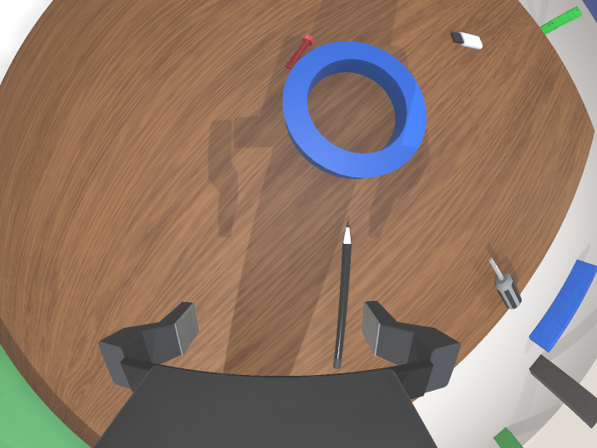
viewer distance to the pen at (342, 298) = 197 millimeters.
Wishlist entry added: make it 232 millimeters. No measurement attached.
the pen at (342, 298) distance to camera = 197 millimeters.
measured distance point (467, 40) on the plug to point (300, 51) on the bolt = 180 millimeters.
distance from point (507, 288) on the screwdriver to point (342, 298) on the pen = 181 millimeters.
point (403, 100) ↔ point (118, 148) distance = 255 millimeters.
